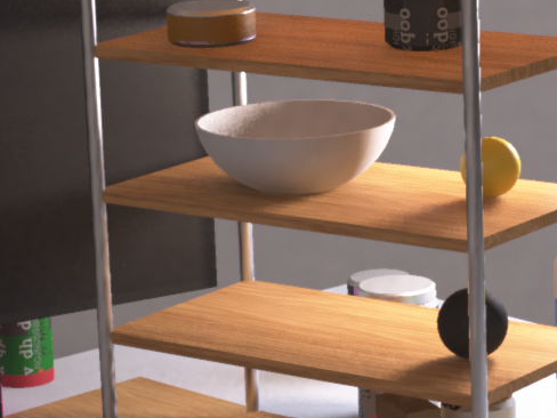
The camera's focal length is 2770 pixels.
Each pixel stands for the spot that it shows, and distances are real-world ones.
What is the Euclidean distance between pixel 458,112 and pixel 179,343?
It's about 11.5 ft.
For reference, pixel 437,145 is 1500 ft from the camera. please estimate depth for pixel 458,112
20.1 ft from the camera.
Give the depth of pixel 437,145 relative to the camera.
About 20.2 ft, going by the photo. Is 1500 ft a typo?
